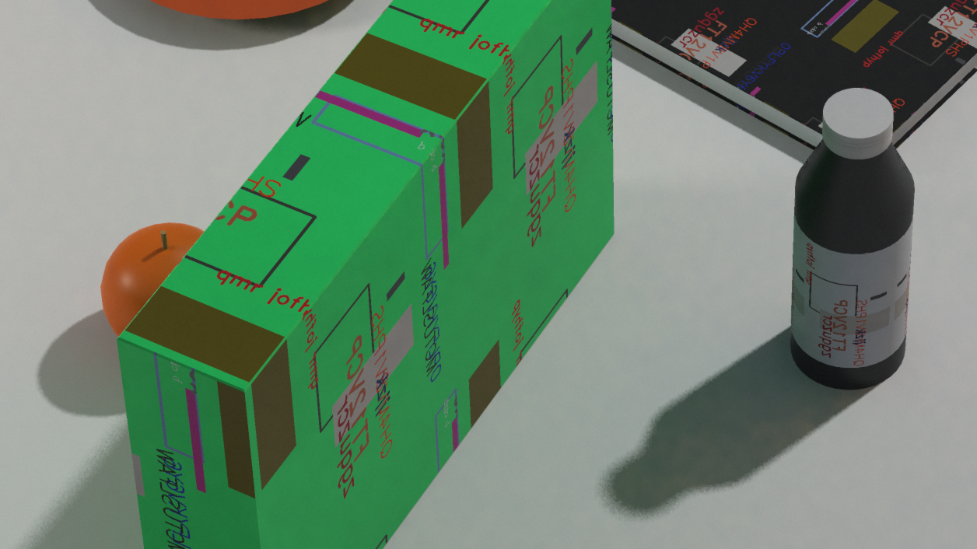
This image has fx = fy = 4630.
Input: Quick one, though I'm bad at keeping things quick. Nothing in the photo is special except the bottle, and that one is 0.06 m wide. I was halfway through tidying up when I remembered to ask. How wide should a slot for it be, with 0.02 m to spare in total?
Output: 0.08 m.
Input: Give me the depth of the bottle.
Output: Roughly 2.35 m.
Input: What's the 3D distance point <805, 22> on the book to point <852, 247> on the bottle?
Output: Roughly 0.27 m.
